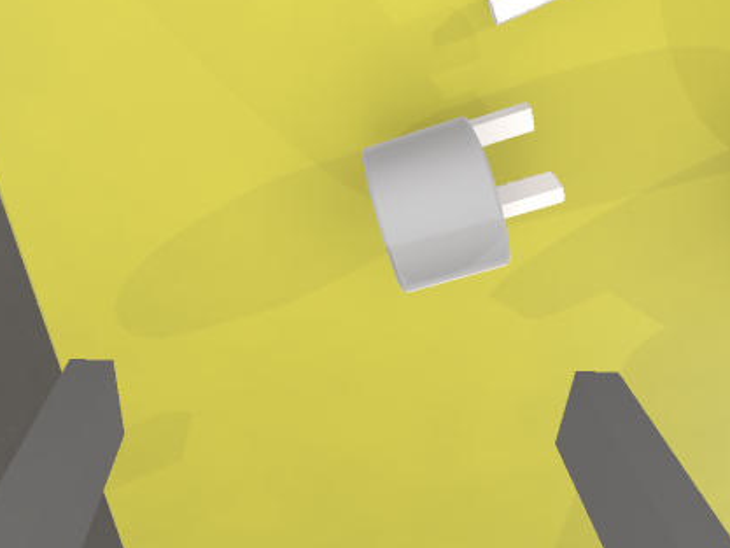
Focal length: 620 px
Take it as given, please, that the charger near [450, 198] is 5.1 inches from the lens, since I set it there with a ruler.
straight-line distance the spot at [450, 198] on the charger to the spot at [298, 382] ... 4.1 inches
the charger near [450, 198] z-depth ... 5.1 inches
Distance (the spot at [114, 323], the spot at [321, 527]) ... 5.3 inches
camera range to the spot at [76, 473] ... 4.3 inches
